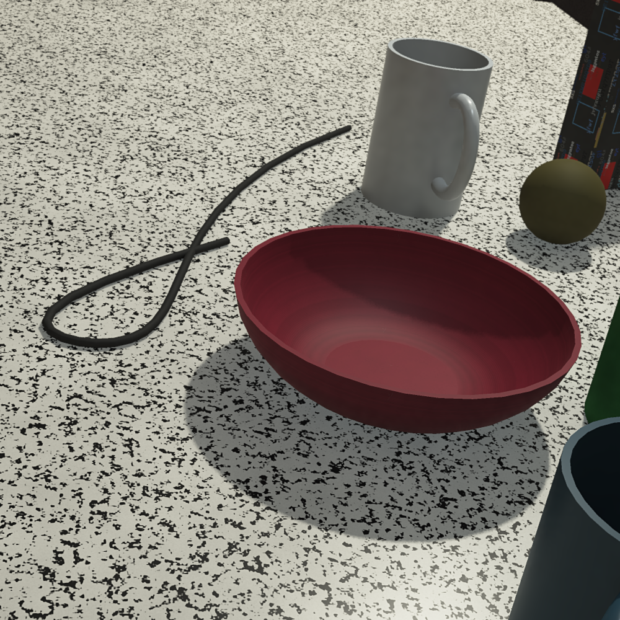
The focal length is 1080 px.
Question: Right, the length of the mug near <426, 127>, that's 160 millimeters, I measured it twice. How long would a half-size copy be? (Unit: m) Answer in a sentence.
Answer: It works out to 0.08 meters.

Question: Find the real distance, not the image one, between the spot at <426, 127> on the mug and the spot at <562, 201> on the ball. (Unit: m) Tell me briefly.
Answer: 0.128 meters

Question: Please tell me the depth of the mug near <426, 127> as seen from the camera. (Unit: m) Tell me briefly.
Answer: Depth: 0.903 meters.

